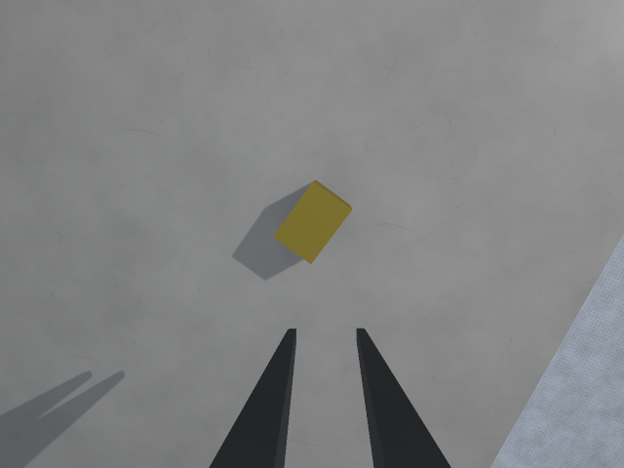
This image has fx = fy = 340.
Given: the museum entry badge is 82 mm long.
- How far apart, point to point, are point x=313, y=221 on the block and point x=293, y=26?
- About 136 mm.
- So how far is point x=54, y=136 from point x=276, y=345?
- About 240 mm.
